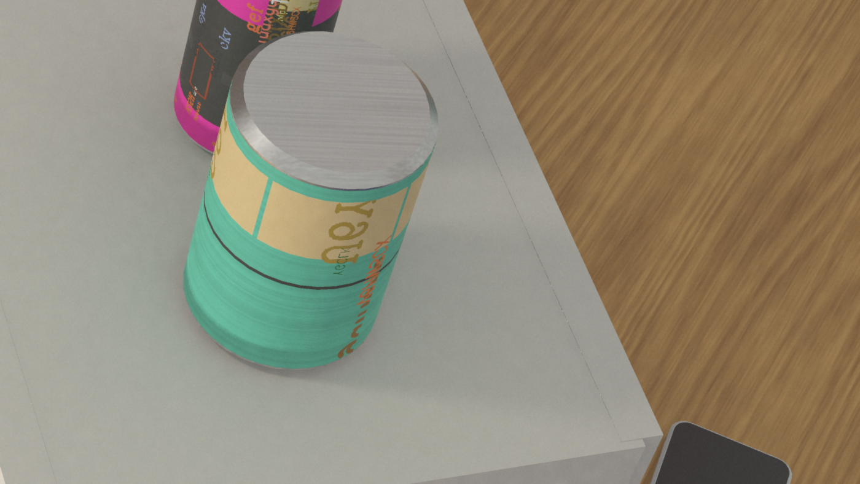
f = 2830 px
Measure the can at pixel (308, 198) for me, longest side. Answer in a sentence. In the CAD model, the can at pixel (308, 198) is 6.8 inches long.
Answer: The overall length of the can at pixel (308, 198) works out to 6.8 inches.
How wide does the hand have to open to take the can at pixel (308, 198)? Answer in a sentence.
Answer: The can at pixel (308, 198) measures 3.9 inches across.
